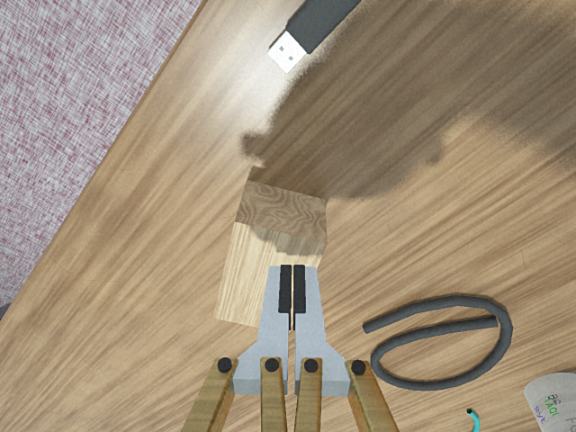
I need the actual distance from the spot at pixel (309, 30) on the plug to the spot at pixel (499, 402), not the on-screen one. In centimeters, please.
Around 33.1 centimeters.
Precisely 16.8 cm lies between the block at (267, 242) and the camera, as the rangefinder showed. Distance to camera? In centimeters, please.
The answer is 16.8 centimeters.
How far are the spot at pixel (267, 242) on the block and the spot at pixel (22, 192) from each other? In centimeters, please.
112.3 centimeters
